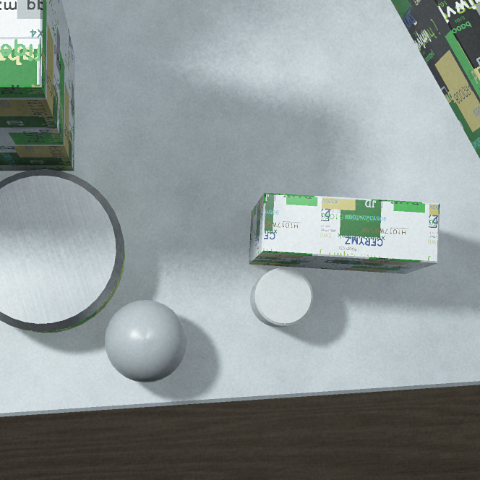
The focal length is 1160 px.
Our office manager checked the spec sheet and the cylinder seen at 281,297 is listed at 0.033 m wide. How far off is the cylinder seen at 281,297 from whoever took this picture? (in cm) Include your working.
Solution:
Actual span ~ 3.3 cm (given)
Endpoints: (259, 319), (303, 276)
Apparent span = sqrt((303 - 259)**2 + (319 - 276)**2) = 62 px
Distance = focal length * actual span / apparent span = 1160 * 3.3 / 62 = 61.7 cm
